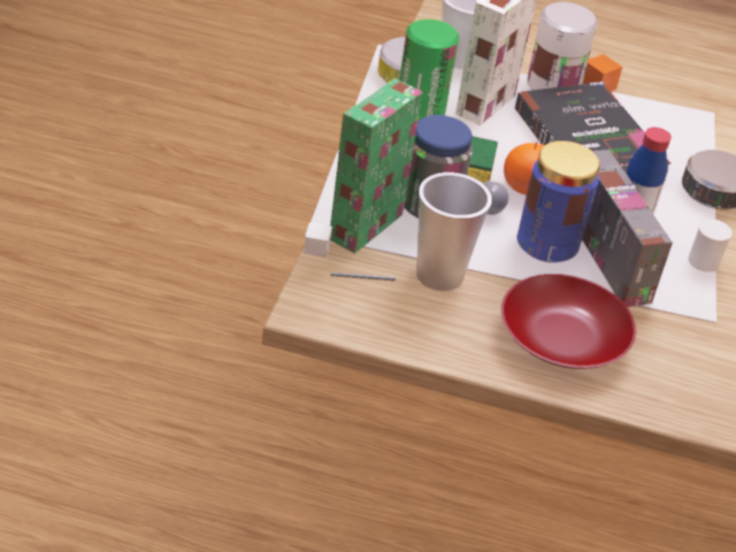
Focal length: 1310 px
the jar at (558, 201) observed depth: 1.43 m
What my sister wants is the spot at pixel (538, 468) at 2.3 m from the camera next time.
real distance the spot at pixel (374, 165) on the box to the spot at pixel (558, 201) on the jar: 0.21 m
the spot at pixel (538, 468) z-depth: 2.16 m
